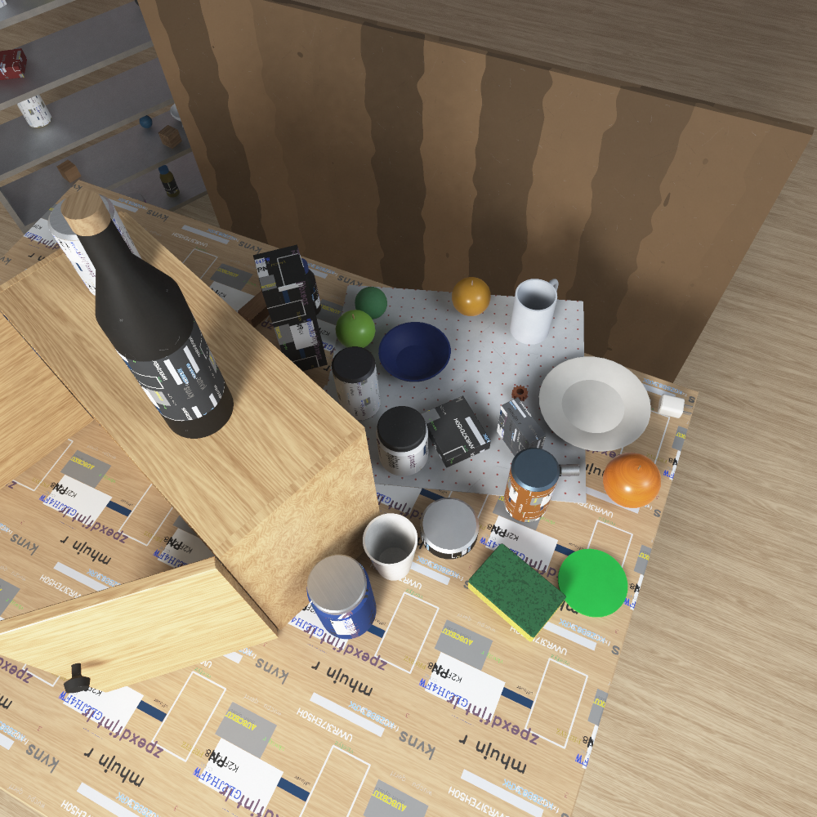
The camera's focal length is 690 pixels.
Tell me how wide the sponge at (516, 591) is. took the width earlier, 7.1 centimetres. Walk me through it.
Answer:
Actual size ~ 7.1 cm (from the question)
There's nothing to calculate: the width is 7.1 cm.
